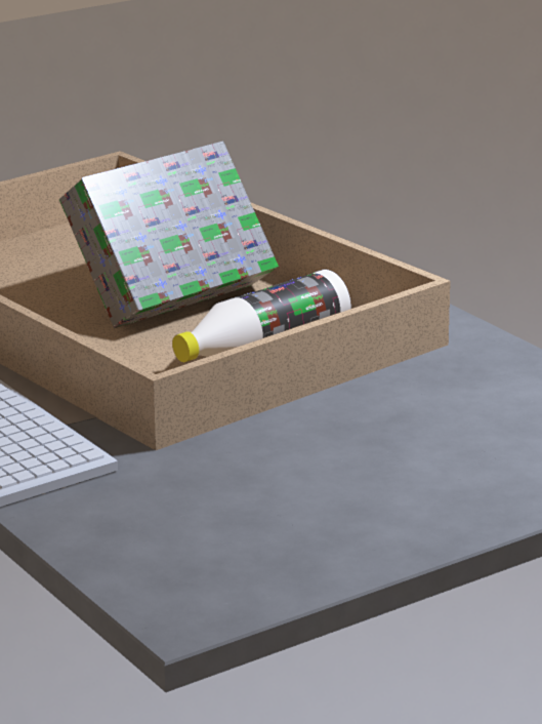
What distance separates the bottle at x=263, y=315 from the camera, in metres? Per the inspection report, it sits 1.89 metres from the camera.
1.89m.

